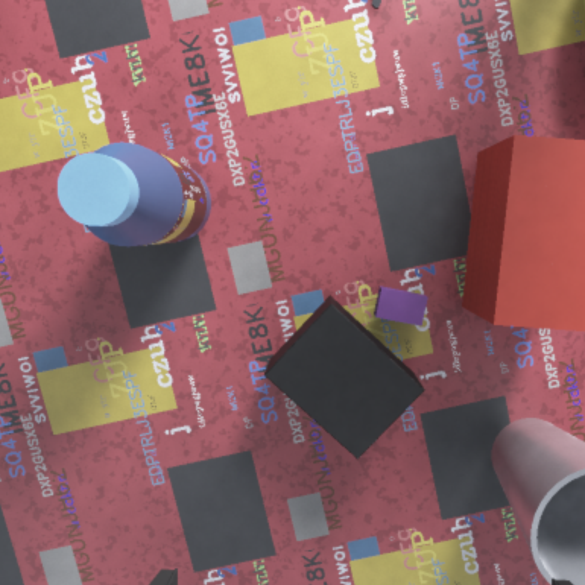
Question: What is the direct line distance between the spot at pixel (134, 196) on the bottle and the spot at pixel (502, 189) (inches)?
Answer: 7.4 inches

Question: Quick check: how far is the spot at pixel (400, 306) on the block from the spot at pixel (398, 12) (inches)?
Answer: 7.1 inches

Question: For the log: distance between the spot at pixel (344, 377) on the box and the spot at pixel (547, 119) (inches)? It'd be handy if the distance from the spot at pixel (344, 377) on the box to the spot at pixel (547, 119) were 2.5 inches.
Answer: 8.1 inches

